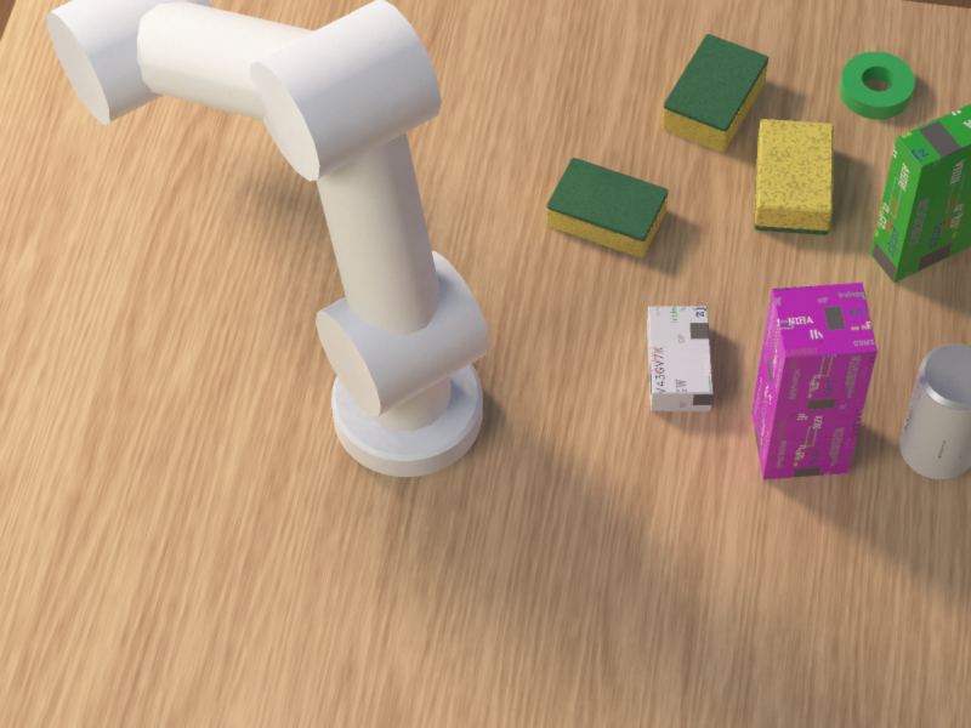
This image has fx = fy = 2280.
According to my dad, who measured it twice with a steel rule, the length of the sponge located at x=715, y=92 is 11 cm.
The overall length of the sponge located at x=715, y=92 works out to 11 cm.
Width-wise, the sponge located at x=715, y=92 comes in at 7 cm.
